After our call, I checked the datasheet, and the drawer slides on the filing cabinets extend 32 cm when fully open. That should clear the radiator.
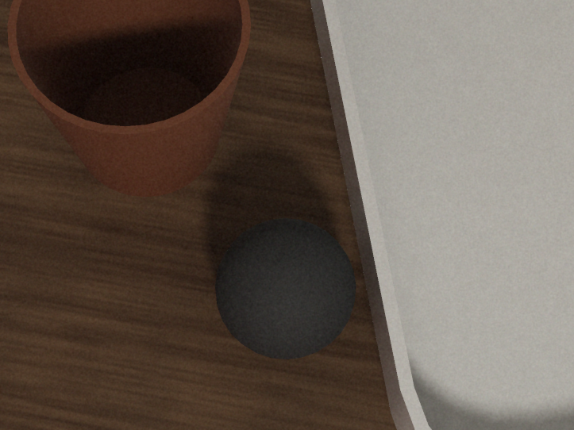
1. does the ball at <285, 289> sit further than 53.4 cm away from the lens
No.
